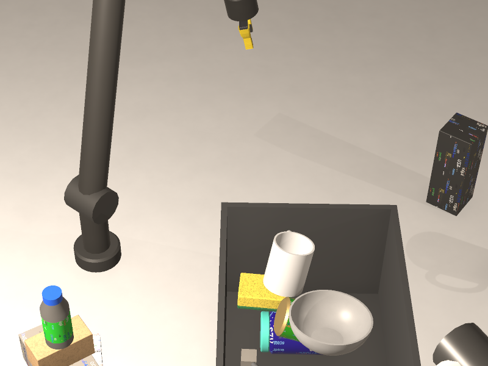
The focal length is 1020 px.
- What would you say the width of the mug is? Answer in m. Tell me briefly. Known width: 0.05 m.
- It's 0.05 m.
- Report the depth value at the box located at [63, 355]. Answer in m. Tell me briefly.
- Depth: 1.24 m.
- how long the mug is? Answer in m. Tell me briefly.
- 0.08 m.
